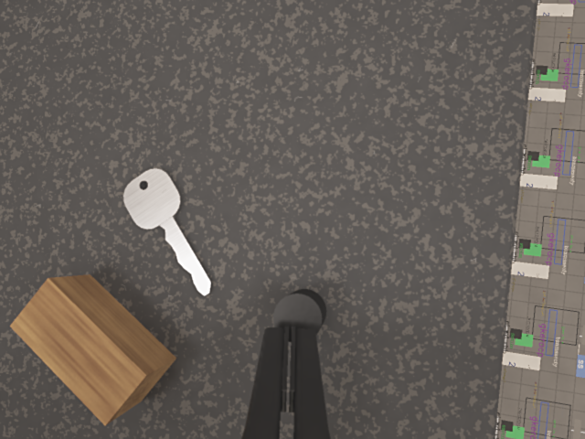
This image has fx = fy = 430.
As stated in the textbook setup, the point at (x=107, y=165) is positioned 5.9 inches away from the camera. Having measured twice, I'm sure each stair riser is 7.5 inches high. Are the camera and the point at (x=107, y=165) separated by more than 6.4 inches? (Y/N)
N.
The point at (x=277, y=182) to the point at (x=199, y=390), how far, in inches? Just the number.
2.8
